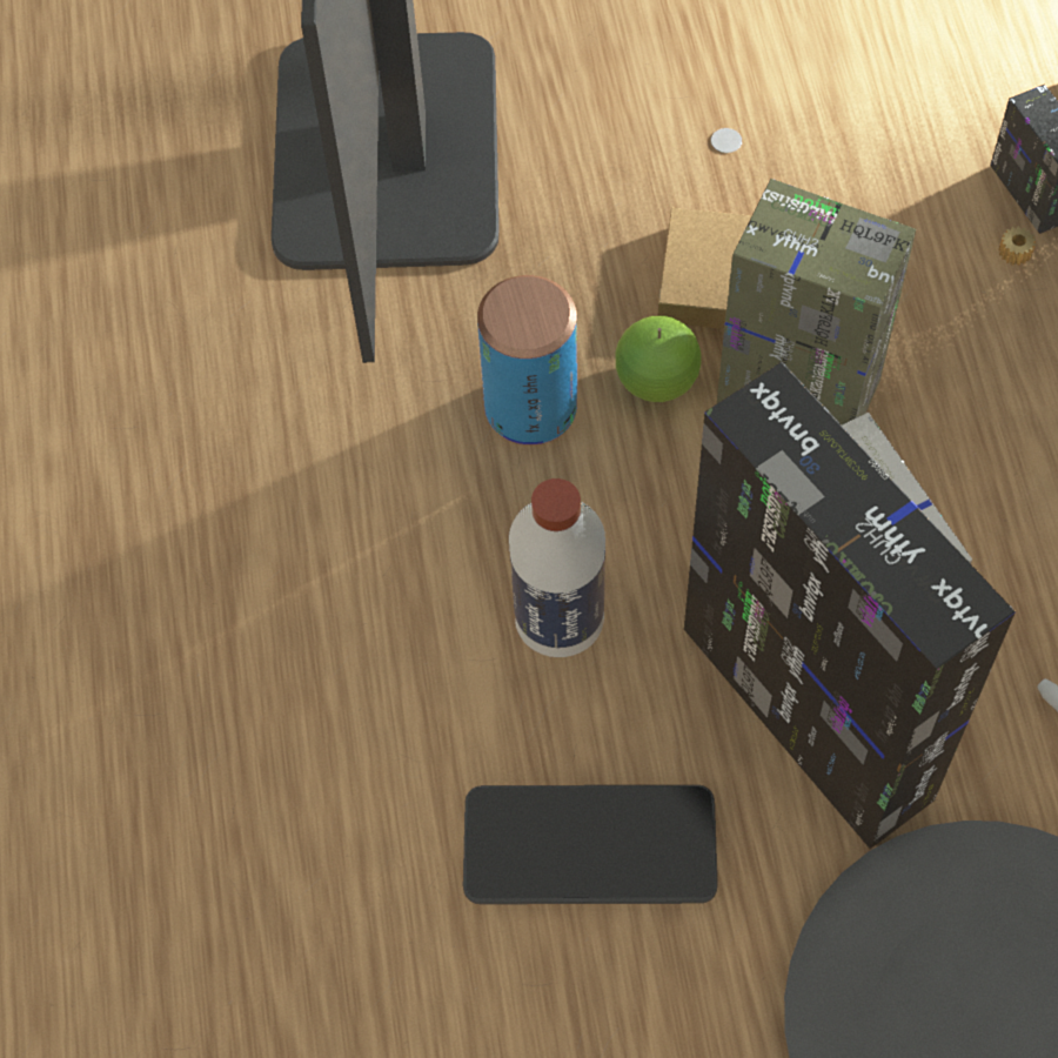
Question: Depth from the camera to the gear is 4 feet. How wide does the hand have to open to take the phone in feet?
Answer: 0.2 feet

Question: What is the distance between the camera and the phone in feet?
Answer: 3.4 feet

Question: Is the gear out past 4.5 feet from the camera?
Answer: no

